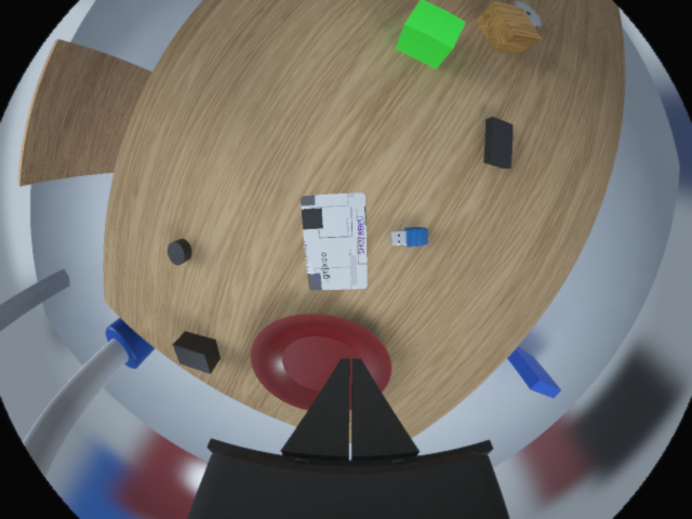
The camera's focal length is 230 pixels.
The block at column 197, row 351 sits 210 mm from the camera.
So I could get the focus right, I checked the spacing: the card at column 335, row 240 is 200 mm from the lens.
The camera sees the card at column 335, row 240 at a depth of 200 mm.
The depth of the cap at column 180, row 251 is 191 mm.
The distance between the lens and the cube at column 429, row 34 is 106 mm.
